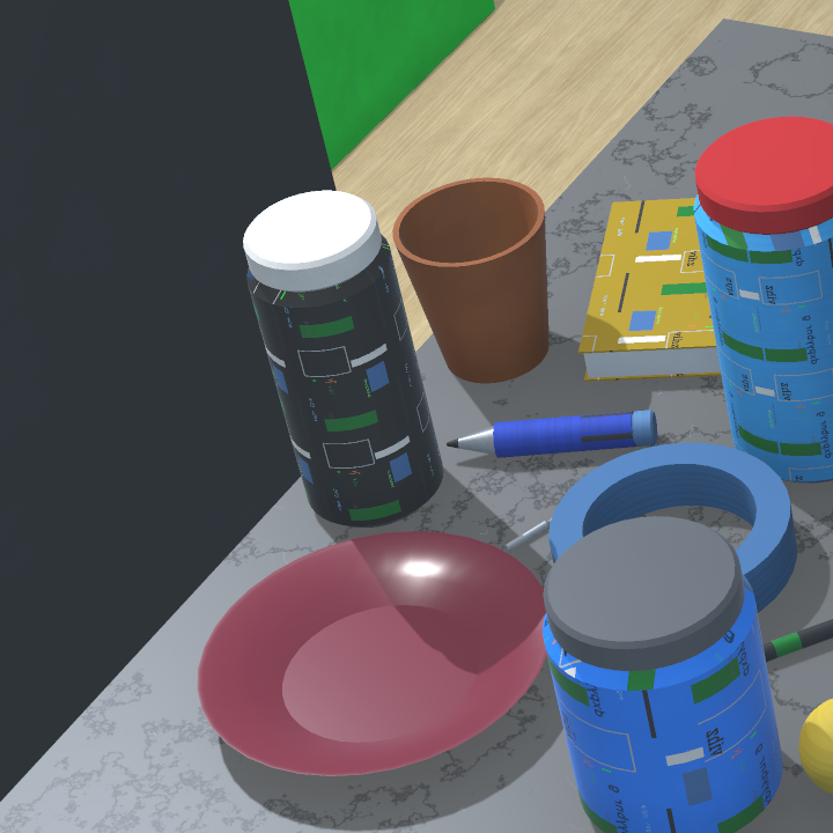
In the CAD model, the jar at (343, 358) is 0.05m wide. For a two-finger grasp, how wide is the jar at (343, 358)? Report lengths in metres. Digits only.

0.05

